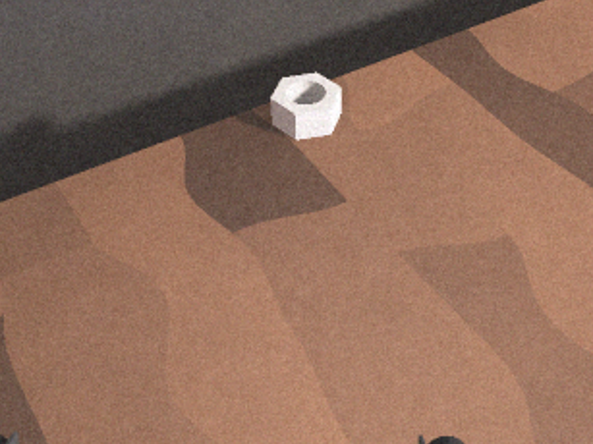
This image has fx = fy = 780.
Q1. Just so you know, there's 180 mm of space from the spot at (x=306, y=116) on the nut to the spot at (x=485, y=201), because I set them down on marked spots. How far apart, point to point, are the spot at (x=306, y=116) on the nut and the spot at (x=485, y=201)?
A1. 180 mm

